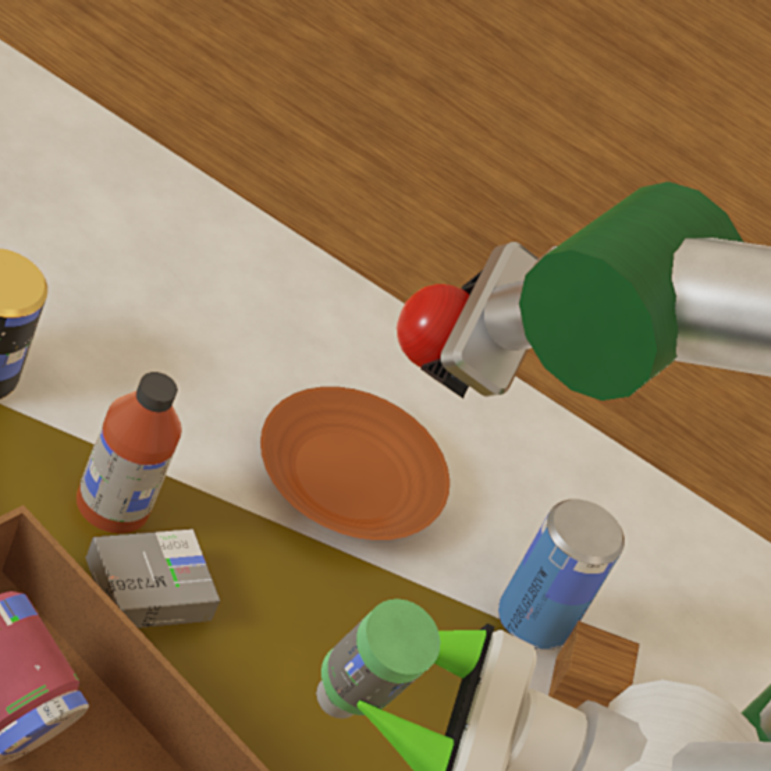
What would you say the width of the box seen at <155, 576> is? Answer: 0.09 metres
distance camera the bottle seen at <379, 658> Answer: 1.76 metres
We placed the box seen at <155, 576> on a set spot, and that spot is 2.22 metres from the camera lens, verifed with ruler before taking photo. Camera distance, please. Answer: 2.22 metres
